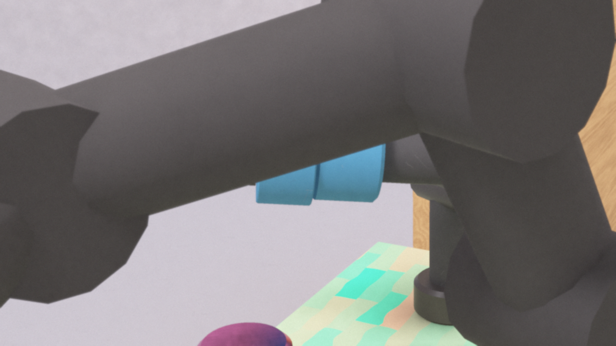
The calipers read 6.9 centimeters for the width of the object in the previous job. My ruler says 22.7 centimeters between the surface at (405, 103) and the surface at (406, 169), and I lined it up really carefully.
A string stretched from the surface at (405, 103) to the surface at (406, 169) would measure 22.7 centimeters.
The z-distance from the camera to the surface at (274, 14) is 245.9 centimeters.
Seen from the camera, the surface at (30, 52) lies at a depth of 253.1 centimeters.
